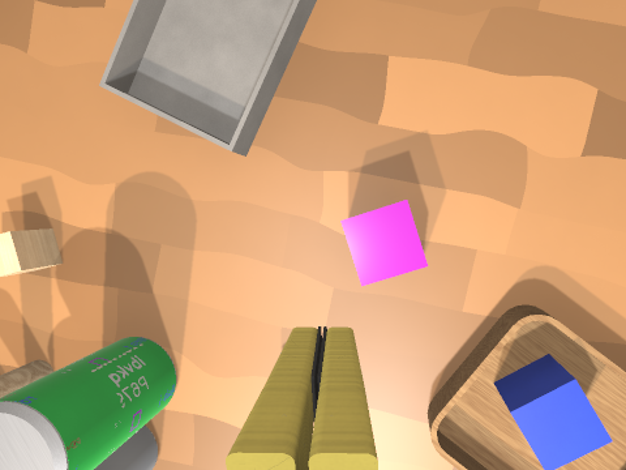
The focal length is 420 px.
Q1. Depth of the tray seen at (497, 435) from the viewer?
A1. About 30.4 centimetres

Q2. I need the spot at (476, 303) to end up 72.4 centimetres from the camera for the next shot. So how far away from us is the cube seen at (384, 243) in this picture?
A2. About 27 centimetres

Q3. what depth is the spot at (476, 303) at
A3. About 30.4 centimetres

